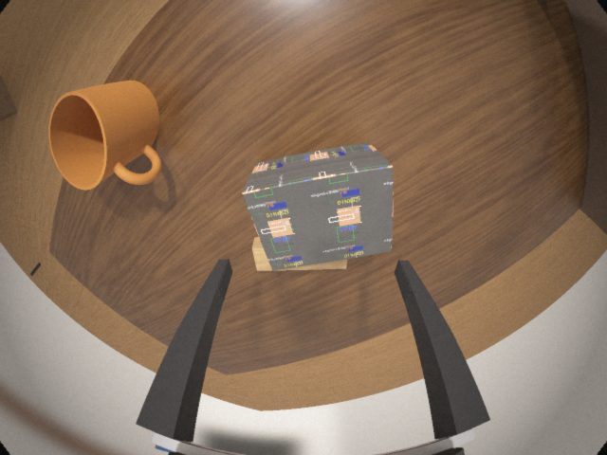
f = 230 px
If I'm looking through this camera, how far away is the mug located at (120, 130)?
approx. 0.136 meters
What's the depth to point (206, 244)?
approx. 0.288 meters
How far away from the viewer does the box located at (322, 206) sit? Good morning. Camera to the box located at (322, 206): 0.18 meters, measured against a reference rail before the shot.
0.18 meters
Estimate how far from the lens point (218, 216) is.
approx. 0.268 meters
